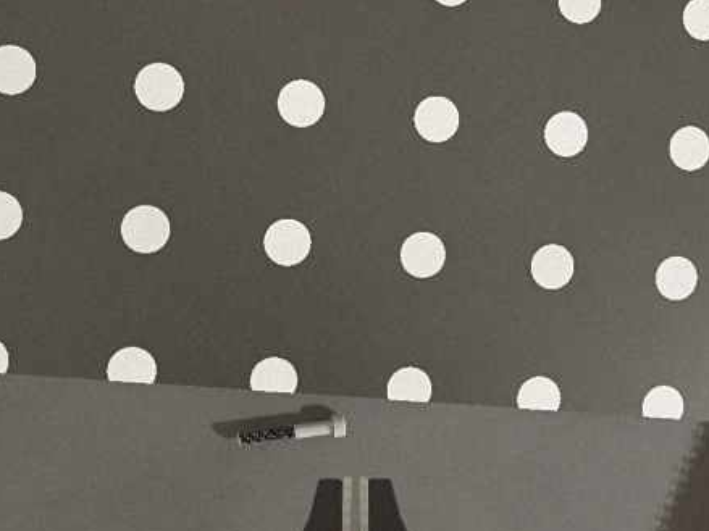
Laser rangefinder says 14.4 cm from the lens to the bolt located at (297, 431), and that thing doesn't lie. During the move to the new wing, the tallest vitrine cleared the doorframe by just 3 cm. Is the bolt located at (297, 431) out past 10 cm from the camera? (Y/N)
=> Y
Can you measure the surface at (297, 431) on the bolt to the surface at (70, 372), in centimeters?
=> 3.5
